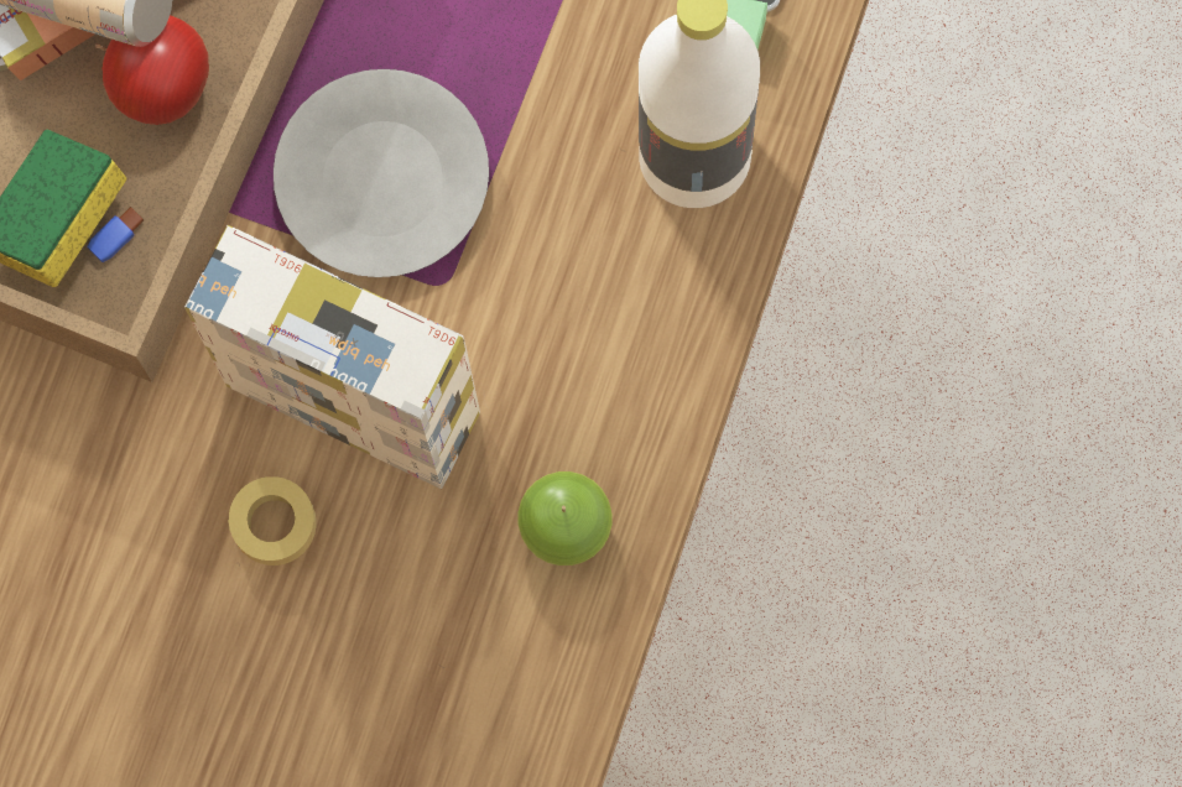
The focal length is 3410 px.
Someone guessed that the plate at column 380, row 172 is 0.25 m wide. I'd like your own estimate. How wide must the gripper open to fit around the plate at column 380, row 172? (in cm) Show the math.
Depth ≈ 230.7 cm
Opposite edges: (274, 173), (488, 173)
Size in pixels = 488 - 274 = 214 px
Real size = depth × size in pixels / focal length = 230.7 × 214 / 3410 = 14.5 cm
